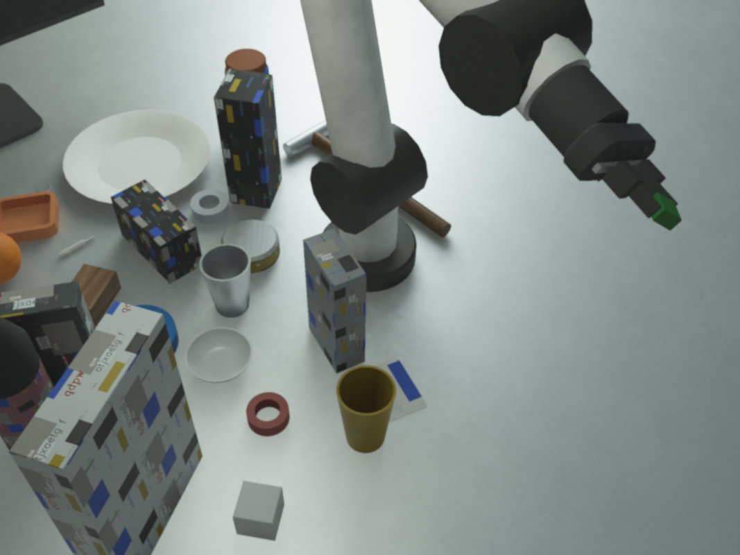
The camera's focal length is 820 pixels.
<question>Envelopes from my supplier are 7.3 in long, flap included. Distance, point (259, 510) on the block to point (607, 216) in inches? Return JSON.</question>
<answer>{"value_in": 28.2}</answer>
